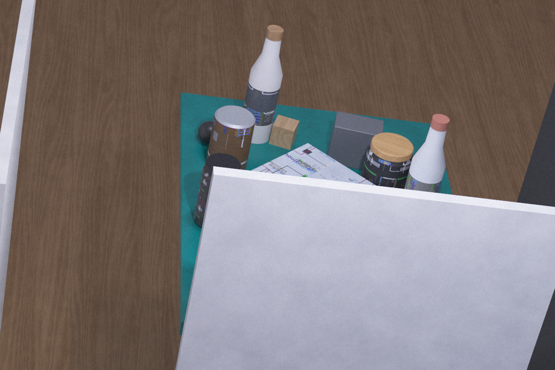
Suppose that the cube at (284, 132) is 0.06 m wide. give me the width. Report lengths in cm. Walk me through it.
Actual size: about 6.0 cm (from the question)
Answer: 6.0 cm
